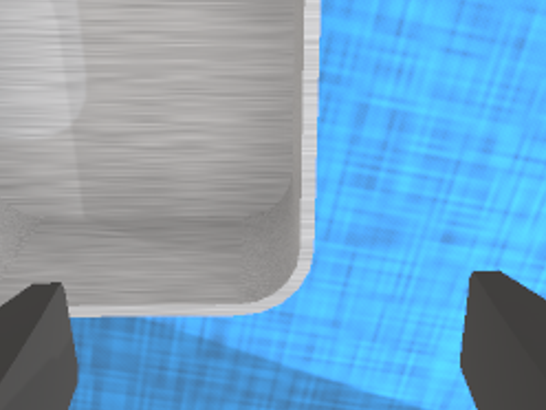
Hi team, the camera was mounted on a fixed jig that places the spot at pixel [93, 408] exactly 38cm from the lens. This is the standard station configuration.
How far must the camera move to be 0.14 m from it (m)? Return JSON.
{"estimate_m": 0.24}

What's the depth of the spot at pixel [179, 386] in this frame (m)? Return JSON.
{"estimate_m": 0.374}

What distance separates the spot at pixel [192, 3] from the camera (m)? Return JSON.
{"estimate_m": 0.283}

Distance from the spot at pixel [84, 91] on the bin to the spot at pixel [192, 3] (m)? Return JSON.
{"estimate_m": 0.063}

